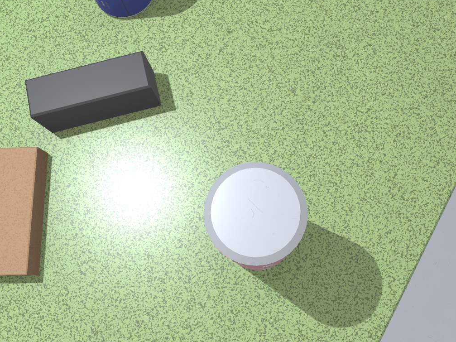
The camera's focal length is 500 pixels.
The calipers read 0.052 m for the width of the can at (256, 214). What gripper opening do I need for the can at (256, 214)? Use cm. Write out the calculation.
True size = 5.2 cm (as stated)
So the width is 5.2 cm.
